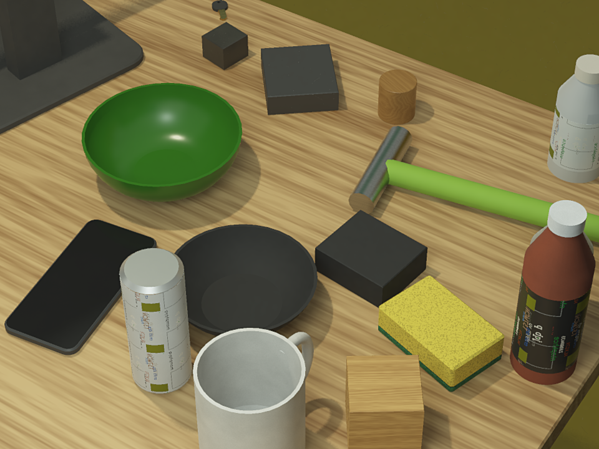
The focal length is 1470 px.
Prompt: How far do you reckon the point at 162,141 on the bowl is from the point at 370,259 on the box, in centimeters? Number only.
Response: 29

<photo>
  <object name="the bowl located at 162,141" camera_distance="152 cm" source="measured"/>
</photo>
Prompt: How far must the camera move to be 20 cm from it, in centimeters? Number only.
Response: 132

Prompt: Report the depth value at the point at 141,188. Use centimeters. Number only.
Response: 140

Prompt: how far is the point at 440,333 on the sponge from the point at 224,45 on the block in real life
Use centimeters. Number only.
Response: 47

